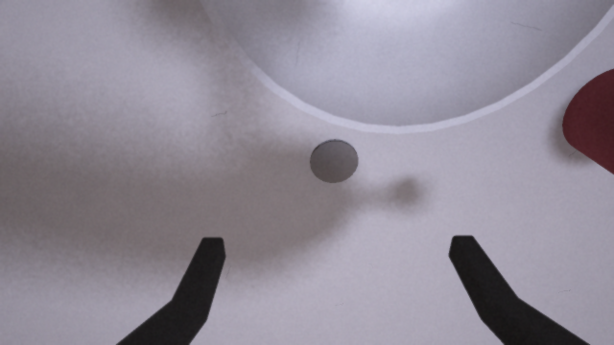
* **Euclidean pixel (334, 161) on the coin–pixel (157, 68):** 8.8 cm
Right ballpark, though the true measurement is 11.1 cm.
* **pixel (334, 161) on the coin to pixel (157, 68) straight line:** 11.1 cm
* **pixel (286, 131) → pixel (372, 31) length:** 7.2 cm
